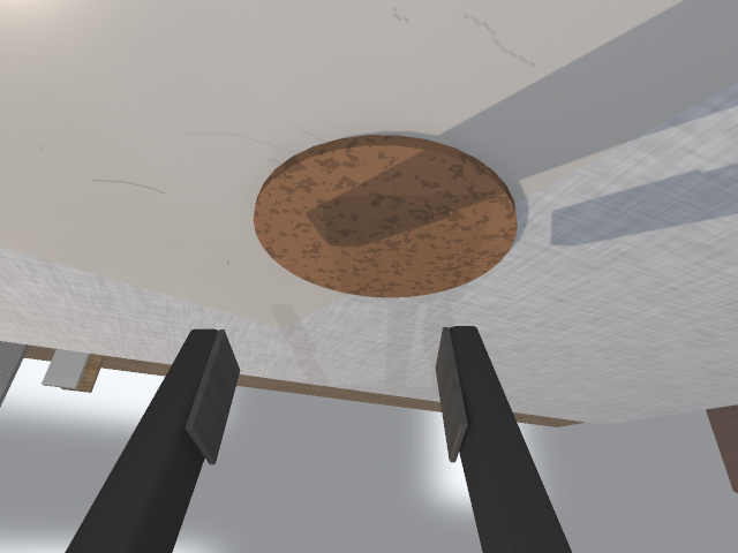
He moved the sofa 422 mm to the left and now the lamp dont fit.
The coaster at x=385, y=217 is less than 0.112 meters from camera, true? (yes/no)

no

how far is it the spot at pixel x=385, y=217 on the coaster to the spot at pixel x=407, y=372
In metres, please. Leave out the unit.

0.205

